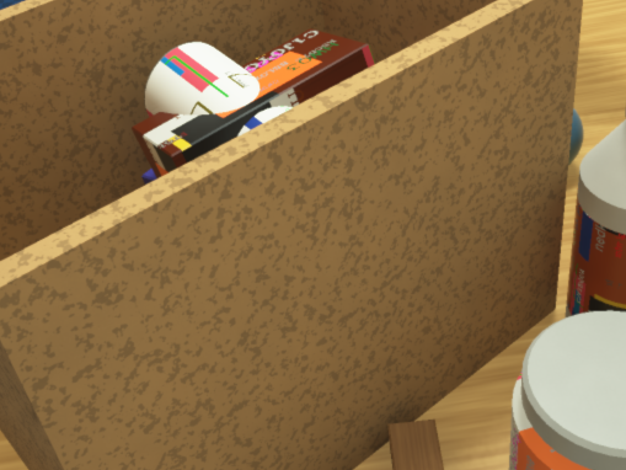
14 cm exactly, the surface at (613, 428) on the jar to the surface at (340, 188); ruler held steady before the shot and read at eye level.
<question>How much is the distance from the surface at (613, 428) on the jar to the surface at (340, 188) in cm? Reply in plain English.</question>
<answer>Using the given value, 14 cm.</answer>
